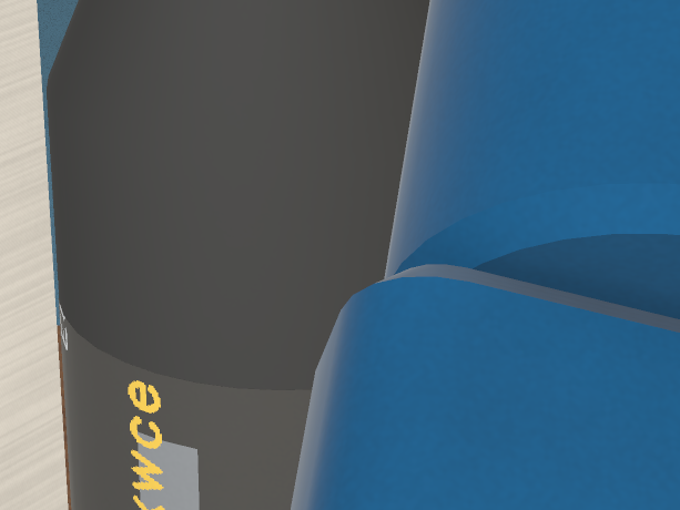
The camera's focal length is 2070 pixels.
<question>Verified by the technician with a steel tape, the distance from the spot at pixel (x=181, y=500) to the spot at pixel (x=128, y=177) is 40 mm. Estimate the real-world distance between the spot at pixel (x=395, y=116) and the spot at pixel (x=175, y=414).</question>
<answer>About 44 mm.</answer>
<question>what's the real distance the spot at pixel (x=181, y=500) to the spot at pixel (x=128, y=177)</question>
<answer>40 mm.</answer>
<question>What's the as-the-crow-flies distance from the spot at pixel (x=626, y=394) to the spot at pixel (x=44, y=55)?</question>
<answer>About 2086 mm.</answer>
